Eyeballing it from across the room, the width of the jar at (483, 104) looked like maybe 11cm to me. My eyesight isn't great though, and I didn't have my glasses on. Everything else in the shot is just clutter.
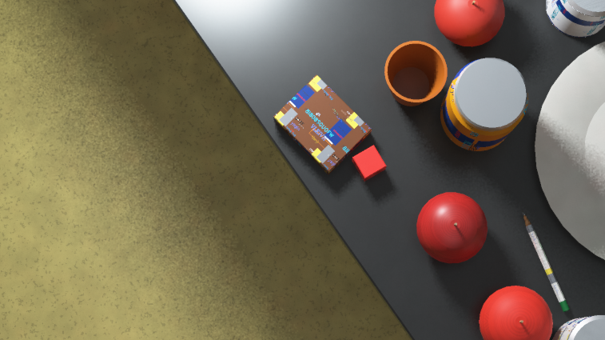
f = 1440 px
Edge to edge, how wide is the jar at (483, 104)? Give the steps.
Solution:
Depth: about 147.2 cm
Edge pixels: (449, 87), (519, 121)
Size in pixels = sqrt((519 - 449)^2 + (121 - 87)^2) = 78 px
Real size = depth * size in pixels / focal length = 147.2 * 78 / 1440 = 8.0 cm
